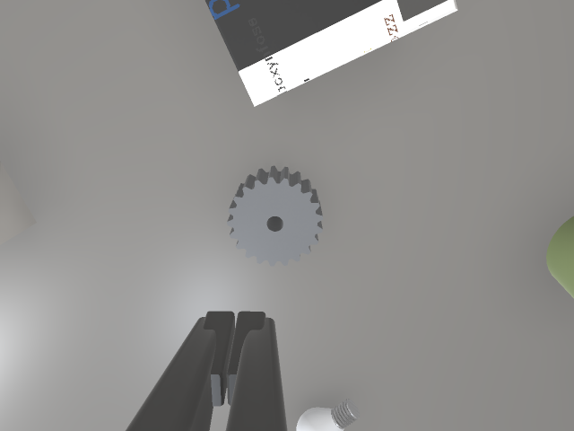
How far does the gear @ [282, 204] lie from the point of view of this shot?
About 16.7 centimeters.
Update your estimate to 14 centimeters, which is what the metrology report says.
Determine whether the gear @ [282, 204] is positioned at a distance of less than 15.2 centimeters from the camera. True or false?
True.
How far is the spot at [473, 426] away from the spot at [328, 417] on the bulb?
About 8.2 centimeters.
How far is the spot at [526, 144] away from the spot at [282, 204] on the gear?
About 9.7 centimeters.
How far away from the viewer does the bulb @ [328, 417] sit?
About 18.3 centimeters.
